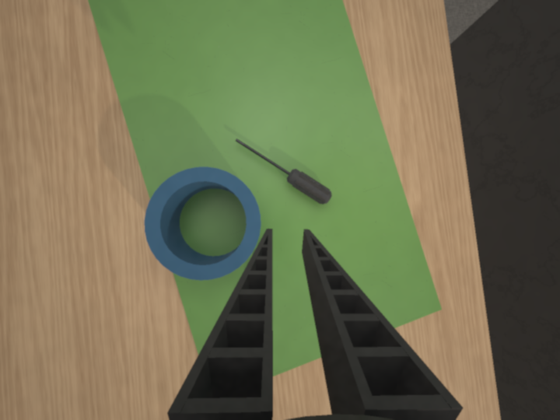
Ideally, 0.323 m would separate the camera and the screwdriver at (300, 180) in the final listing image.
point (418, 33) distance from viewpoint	0.283 m
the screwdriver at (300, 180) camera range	0.239 m
